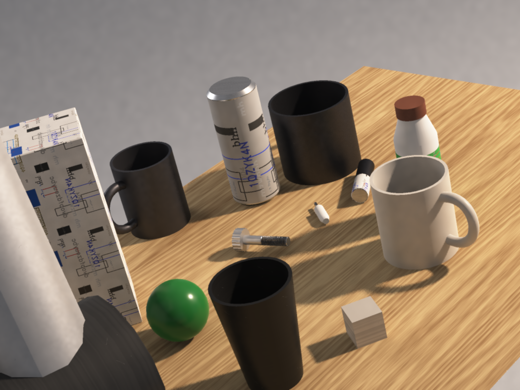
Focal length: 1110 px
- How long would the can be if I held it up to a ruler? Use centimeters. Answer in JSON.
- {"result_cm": 14}
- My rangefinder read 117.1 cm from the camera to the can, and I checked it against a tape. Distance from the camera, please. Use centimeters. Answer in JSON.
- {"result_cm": 117.1}
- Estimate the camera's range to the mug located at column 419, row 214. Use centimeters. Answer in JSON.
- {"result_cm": 102}
